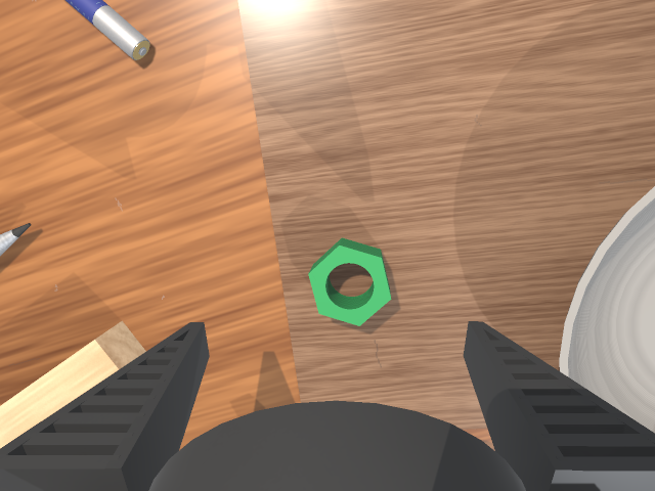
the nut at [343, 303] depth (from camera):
0.196 m.
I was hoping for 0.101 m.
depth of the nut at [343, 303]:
0.196 m.
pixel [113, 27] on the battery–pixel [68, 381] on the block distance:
0.159 m.
